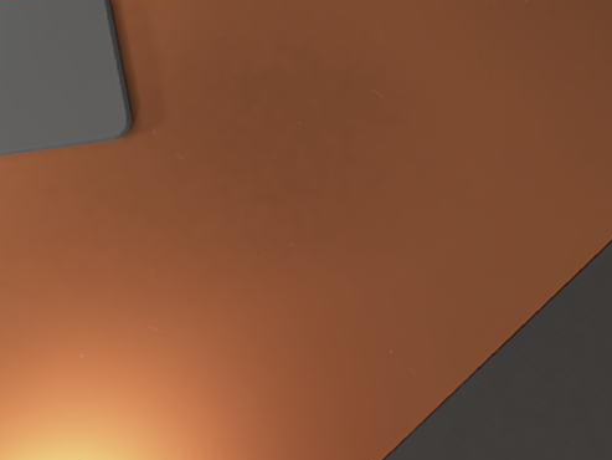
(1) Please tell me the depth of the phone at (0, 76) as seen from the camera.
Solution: 34.5 cm
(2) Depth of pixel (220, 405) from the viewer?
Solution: 38.5 cm
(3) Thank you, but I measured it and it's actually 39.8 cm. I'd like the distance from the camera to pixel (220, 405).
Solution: 39.8 cm
